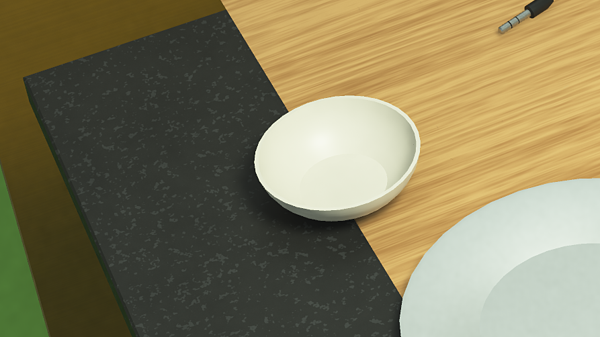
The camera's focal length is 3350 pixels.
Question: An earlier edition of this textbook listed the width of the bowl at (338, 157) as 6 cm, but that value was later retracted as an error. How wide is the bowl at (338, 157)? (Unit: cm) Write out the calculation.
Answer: Distance from the camera ~ 244.9 cm
Edges: (256, 173), (419, 143)
Apparent size = sqrt((419 - 256)**2 + (173 - 143)**2) = 166 px
Real size = distance from the camera * apparent size / focal length = 244.9 * 166 / 3350 = 12.1 cm
